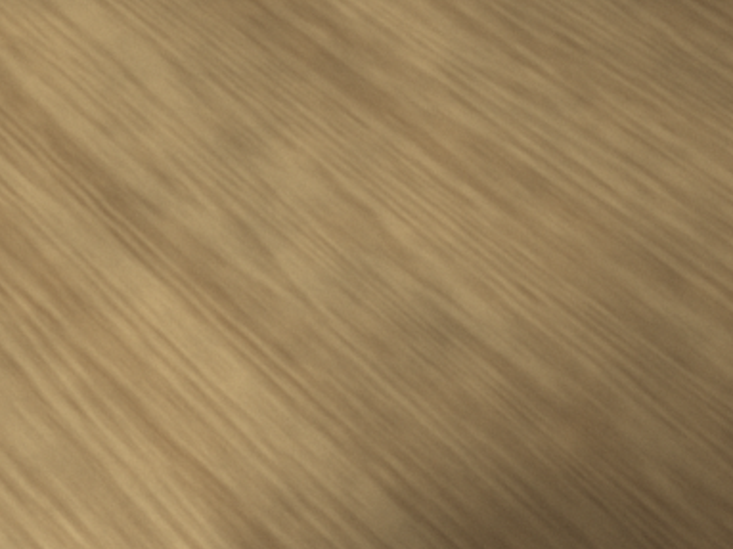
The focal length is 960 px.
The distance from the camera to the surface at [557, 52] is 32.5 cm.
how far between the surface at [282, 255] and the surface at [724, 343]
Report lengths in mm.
I get 127 millimeters.
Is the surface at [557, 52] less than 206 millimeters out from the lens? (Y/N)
N.
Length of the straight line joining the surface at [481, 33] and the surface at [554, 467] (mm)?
Straight line: 155 millimeters.
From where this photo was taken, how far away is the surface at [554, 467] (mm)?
245 millimeters from the camera.
